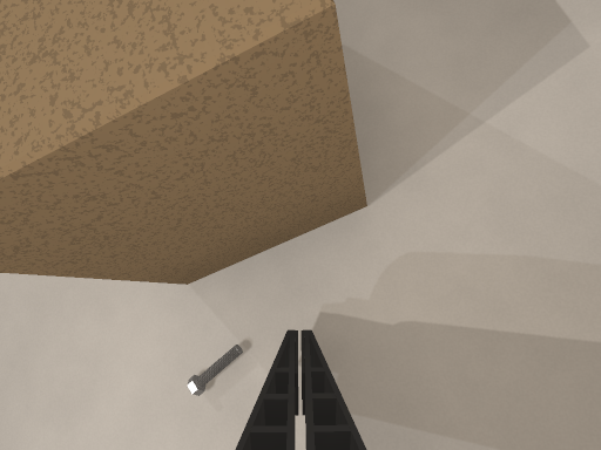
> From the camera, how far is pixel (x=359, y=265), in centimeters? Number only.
12.6
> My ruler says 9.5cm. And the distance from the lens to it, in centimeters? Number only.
9.5
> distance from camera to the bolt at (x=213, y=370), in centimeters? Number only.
9.5
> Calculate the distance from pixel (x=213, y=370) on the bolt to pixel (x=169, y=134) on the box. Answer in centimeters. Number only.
7.6
